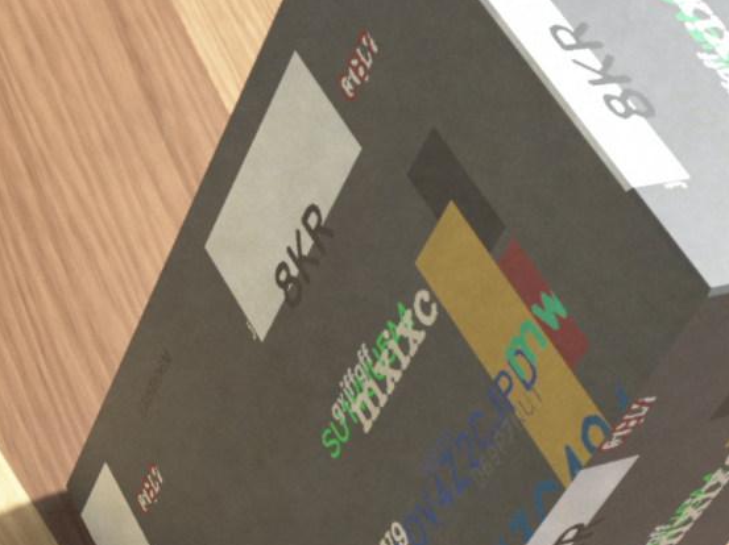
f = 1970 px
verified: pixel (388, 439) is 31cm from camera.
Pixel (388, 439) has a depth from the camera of 31cm.
